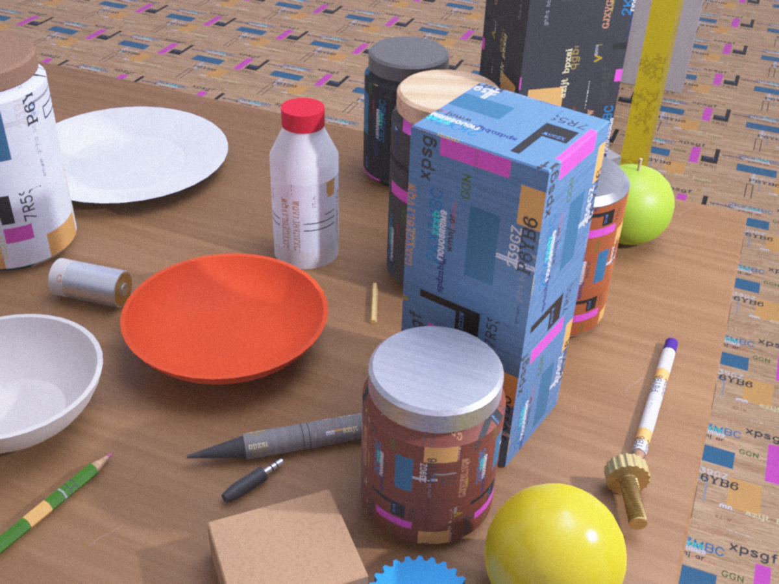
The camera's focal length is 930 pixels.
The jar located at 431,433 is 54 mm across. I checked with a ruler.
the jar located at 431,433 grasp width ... 54 mm.
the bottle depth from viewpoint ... 503 mm.
